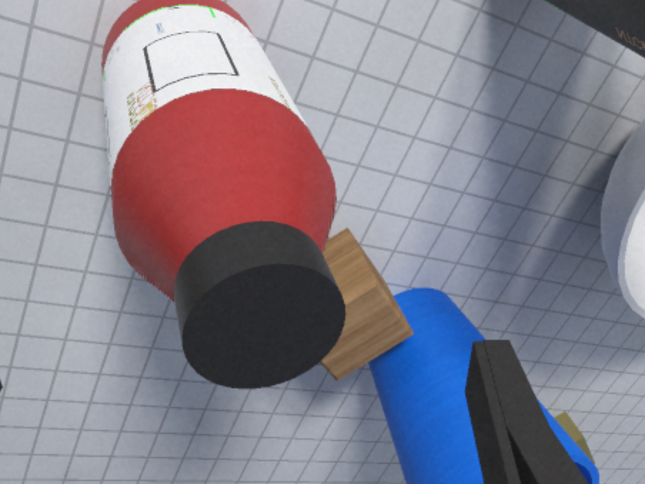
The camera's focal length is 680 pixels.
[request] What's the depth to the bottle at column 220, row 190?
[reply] 0.129 metres
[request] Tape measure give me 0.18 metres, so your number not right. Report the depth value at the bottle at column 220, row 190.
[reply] 0.18 metres
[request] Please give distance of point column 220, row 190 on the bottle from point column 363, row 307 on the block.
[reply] 0.184 metres
